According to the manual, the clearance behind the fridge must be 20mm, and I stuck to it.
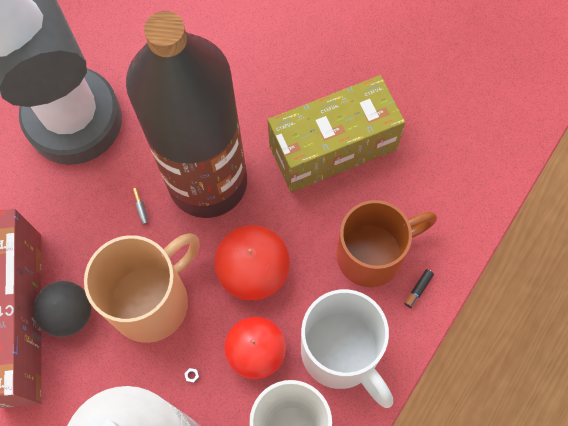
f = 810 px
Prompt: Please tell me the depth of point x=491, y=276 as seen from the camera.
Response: About 1590mm.

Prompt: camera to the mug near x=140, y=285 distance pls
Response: About 855mm.

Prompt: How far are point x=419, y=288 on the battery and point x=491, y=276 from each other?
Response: About 794mm.

